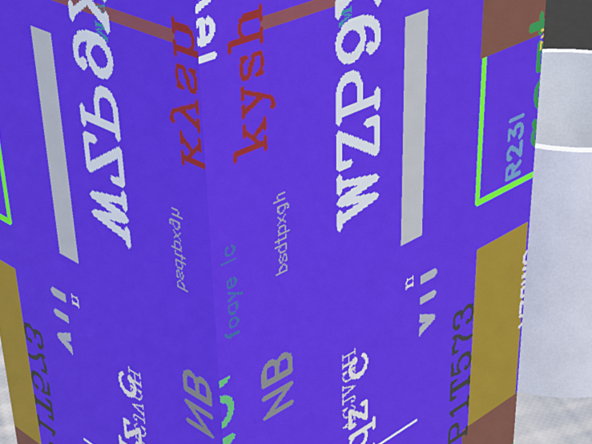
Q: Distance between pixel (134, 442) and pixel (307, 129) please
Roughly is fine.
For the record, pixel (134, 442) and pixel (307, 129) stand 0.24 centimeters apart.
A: I think there's been a mix-up: it looks like 7 centimeters, not 0.24 centimeters.
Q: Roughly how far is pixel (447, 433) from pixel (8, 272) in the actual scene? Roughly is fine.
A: about 9 centimeters
